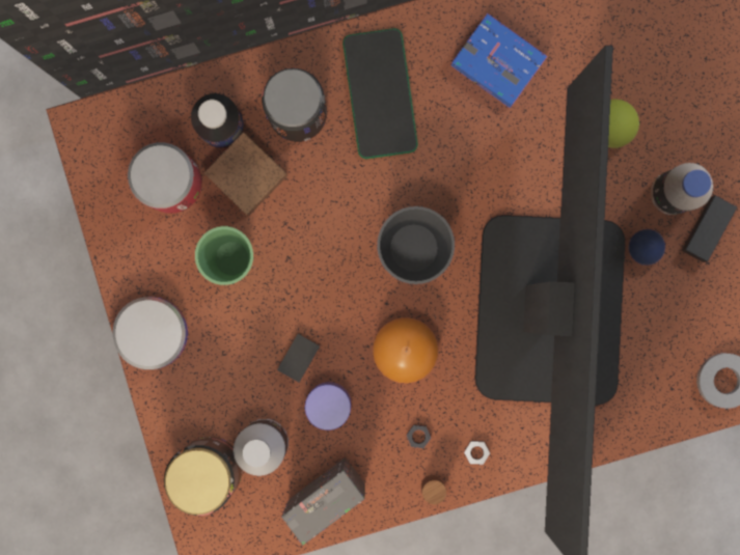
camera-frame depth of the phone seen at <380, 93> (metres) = 2.02
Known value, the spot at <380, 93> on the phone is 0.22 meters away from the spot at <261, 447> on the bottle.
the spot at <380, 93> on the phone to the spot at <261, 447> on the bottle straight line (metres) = 0.22
